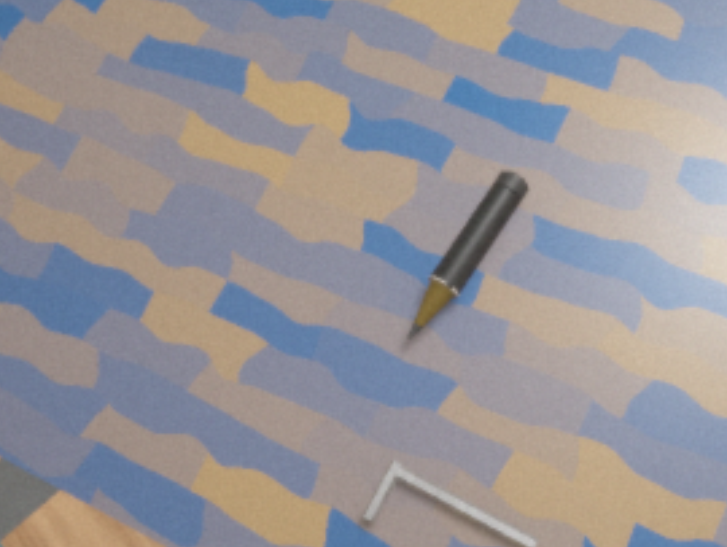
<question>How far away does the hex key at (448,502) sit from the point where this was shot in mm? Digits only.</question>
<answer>320</answer>
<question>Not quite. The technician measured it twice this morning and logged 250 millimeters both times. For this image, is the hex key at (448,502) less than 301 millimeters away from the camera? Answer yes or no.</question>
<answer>Yes.</answer>
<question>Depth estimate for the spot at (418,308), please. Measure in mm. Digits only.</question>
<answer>279</answer>
